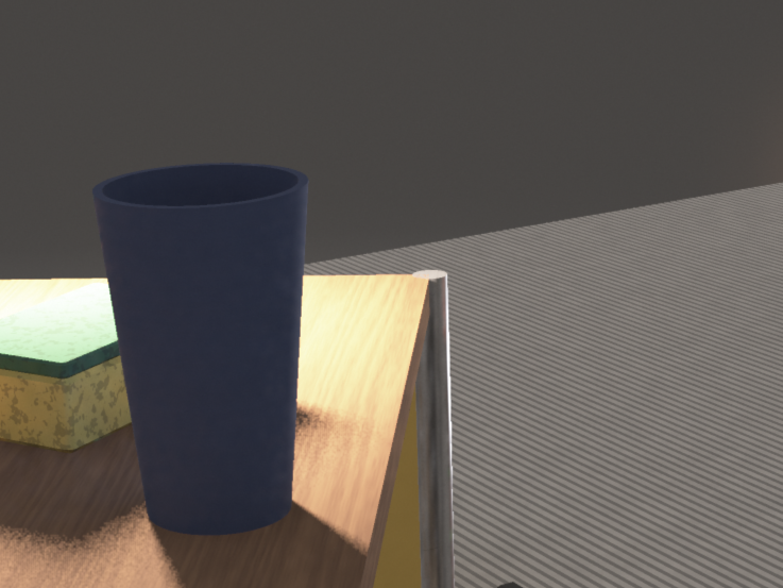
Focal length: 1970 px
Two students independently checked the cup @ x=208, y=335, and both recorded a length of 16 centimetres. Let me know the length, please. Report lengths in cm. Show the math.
Physical size ≈ 16.0 cm (your figure)
There's nothing to calculate: the length is 16.0 cm.
